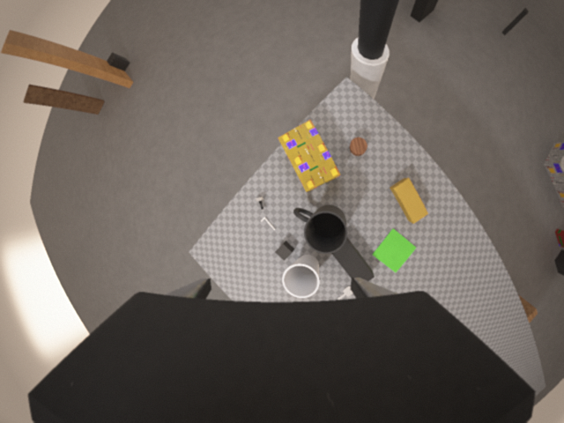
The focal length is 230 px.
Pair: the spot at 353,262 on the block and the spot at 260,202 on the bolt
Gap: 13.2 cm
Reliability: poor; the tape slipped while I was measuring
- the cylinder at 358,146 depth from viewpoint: 44.1 cm.
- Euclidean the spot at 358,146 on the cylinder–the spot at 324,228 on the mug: 19.3 cm.
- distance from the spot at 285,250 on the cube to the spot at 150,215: 175.7 cm.
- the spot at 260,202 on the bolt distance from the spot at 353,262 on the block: 24.9 cm.
